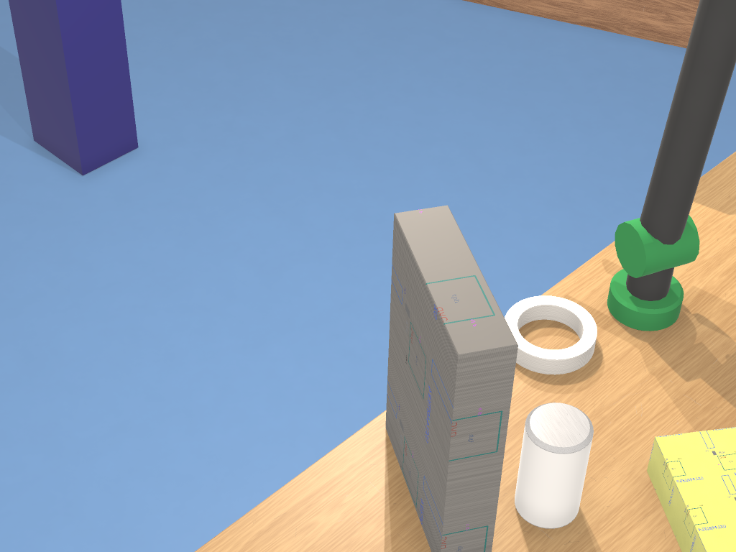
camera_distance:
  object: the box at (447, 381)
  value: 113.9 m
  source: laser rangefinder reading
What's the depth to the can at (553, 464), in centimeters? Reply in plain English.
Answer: About 126.2 cm.
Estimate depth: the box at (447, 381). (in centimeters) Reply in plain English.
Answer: About 113.9 cm, going by the photo. Is 113.9 m a typo?
